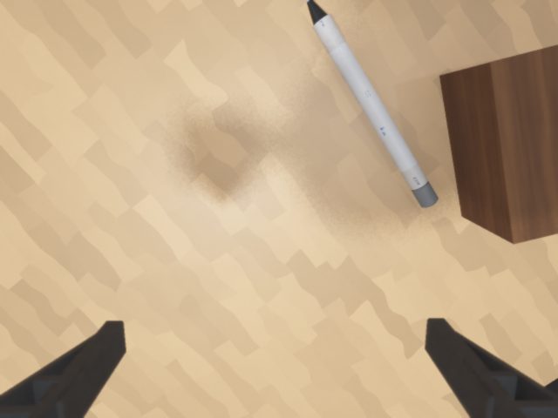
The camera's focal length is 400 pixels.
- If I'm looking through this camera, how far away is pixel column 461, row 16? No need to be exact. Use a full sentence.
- Measured from the camera, pixel column 461, row 16 is 0.22 m away.
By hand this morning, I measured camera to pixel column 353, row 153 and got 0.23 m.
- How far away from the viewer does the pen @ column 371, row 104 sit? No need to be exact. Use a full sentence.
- The camera sees the pen @ column 371, row 104 at a depth of 0.21 m.
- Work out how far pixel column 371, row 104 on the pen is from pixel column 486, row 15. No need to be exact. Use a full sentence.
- In the real scene, pixel column 371, row 104 on the pen and pixel column 486, row 15 are separated by 0.08 m, point to point.
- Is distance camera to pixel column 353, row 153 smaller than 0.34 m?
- Yes.
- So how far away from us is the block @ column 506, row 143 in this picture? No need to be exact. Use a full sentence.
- The range from the camera to the block @ column 506, row 143 is 0.18 m.
